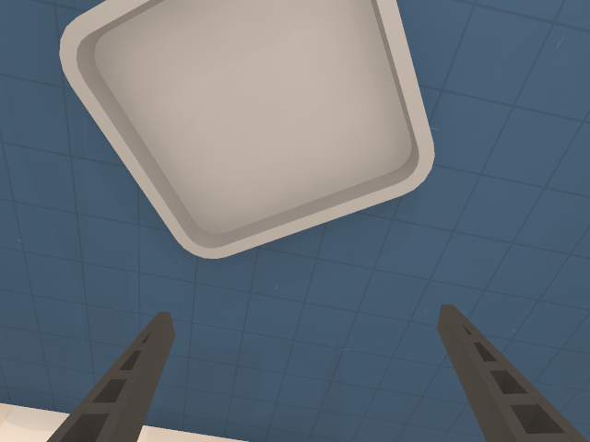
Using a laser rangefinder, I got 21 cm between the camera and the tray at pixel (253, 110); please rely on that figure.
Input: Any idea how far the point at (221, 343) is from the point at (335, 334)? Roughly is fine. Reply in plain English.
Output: The point at (221, 343) and the point at (335, 334) are 9 cm apart.
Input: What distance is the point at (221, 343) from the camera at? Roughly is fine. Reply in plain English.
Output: The camera sees the point at (221, 343) at a depth of 31 cm.
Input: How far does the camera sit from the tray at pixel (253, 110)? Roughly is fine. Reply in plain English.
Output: The distance from the camera to the tray at pixel (253, 110) is 21 cm.
